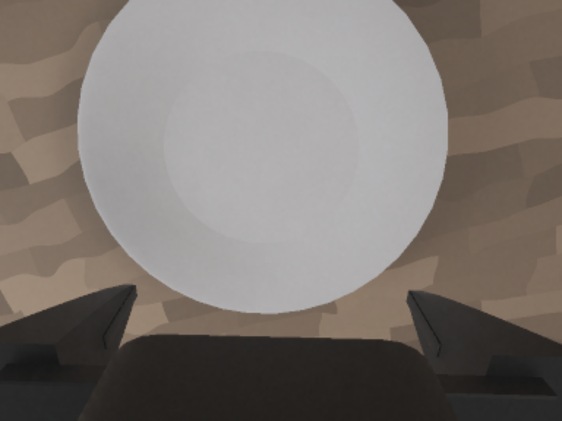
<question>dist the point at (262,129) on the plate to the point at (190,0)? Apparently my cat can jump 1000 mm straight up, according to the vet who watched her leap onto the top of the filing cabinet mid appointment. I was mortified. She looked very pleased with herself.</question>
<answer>86 mm</answer>
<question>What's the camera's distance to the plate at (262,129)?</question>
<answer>252 mm</answer>
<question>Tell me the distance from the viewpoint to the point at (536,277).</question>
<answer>299 mm</answer>
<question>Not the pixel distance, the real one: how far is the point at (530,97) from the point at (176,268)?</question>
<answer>267 mm</answer>
